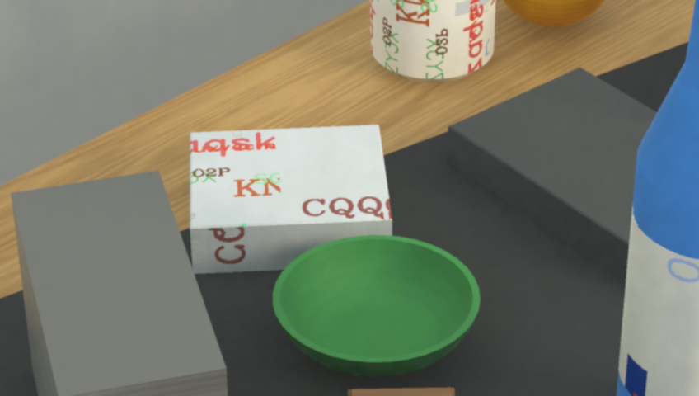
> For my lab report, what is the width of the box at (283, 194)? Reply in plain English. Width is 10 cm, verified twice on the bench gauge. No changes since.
10 cm
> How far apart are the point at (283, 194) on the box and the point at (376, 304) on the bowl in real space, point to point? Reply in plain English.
It comes to 8 cm.
